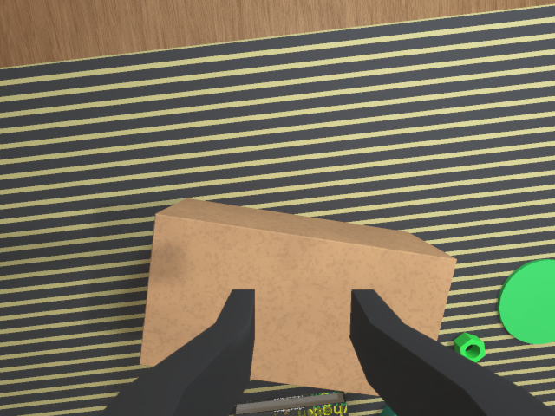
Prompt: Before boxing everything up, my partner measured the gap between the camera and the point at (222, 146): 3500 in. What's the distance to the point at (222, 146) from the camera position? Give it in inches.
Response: 3500 in can't be right. It looks like about 13.3 in.

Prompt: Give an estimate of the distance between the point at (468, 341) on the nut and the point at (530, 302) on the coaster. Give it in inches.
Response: 3.1 in

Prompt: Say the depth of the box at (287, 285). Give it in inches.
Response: 10.2 in

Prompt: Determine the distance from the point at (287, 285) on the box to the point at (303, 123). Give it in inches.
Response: 6.4 in

